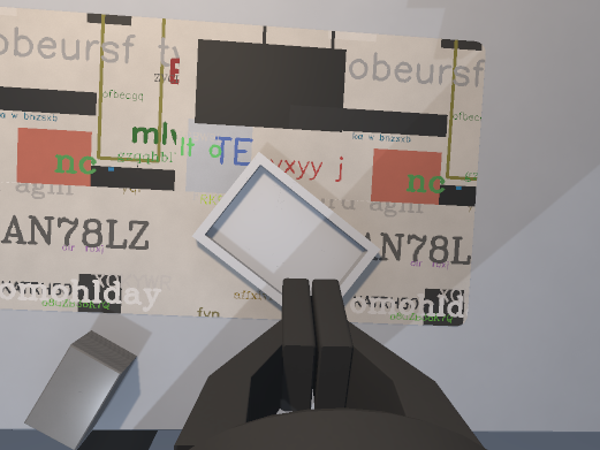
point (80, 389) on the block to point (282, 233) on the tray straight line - 20 cm
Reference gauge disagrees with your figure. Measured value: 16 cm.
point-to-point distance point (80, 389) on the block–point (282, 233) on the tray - 16 cm
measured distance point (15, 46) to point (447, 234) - 32 cm
